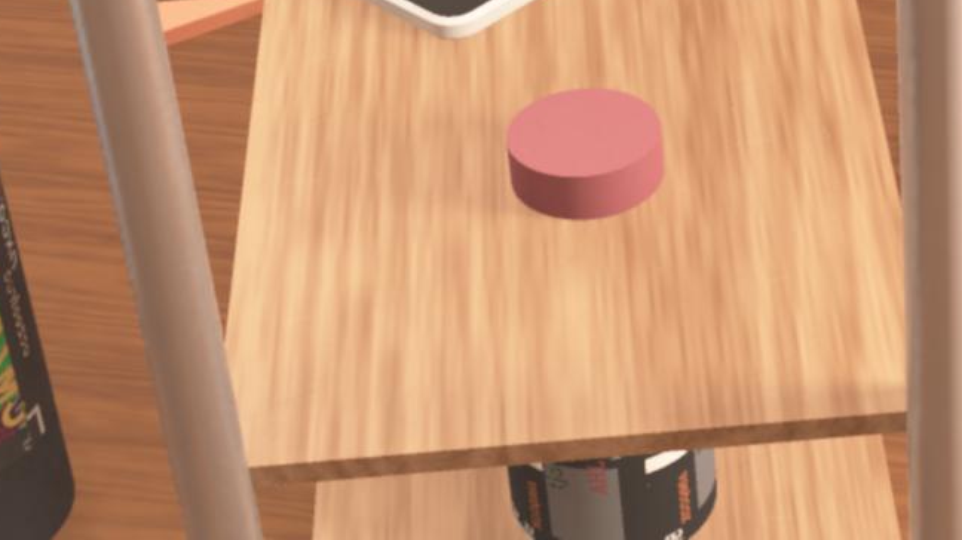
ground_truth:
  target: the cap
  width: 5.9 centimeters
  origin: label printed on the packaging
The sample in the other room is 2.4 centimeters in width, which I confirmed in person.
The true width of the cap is 5.9 centimeters.
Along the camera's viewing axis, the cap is 107.3 centimeters out.
